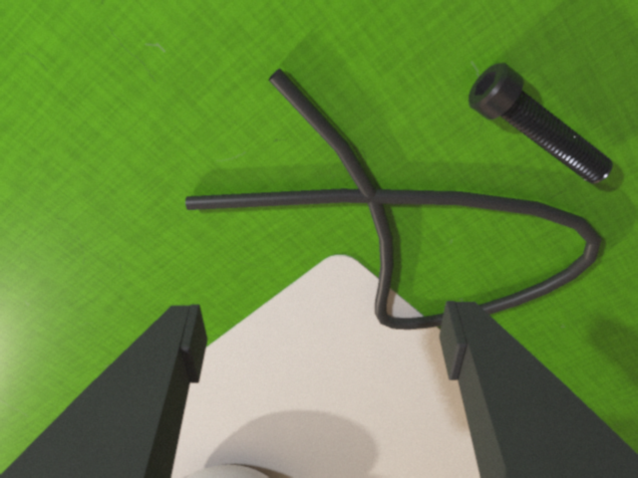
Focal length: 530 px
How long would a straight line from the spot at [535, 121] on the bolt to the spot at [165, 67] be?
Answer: 137 mm
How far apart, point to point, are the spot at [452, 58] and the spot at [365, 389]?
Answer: 194 mm
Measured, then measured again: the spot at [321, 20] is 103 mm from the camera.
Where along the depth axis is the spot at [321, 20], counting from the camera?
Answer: 103 mm
